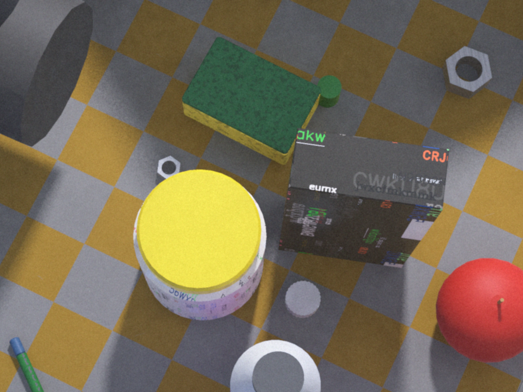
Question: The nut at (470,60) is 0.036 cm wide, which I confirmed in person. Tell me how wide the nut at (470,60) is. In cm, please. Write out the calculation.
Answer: 0.036 cm can't be right, so I'll go by the picture.
Distance ≈ 89.3 cm
Edge pixels: (444, 63), (489, 81)
Span in the image = sqrt((489 - 444)^2 + (81 - 63)^2) = 48 px
Focal length ≈ 1190 px
Real span = distance * span in the image / focal length = 89.3 * 48 / 1190 = 3.6 cm
